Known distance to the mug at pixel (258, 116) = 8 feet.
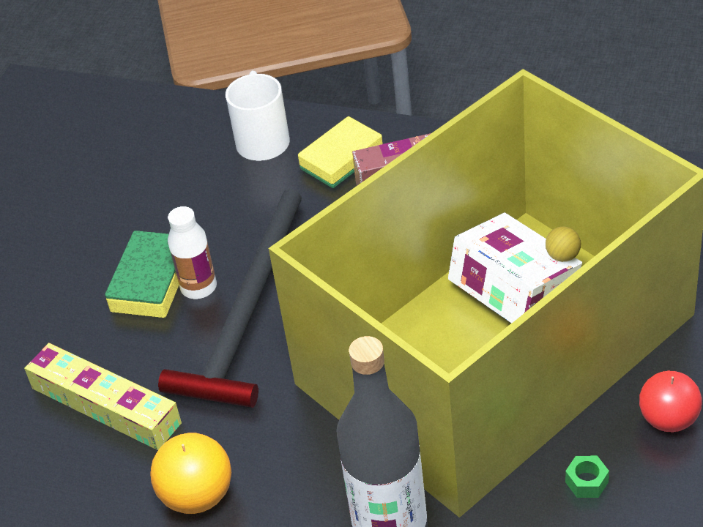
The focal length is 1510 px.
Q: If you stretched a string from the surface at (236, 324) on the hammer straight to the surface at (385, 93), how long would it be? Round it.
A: 7 feet
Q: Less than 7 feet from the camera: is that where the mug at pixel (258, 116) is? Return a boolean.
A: false
